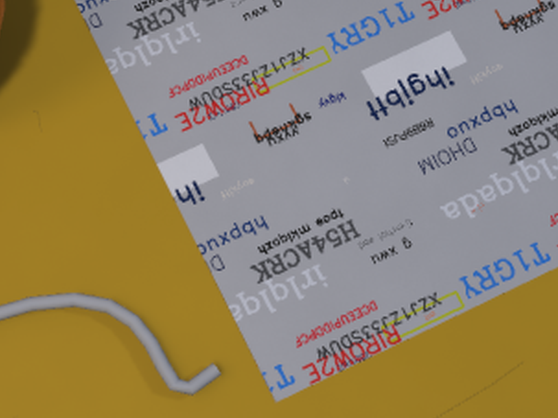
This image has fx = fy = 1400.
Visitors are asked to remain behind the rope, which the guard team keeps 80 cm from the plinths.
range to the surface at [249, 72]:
45 cm
